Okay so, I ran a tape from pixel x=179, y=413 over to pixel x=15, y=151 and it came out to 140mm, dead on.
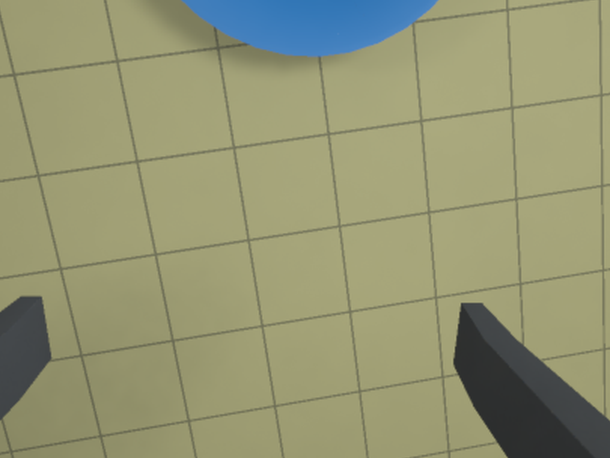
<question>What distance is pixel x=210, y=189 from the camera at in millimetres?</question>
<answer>231mm</answer>
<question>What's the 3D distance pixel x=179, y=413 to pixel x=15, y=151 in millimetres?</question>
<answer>140mm</answer>
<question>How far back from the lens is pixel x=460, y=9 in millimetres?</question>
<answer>226mm</answer>
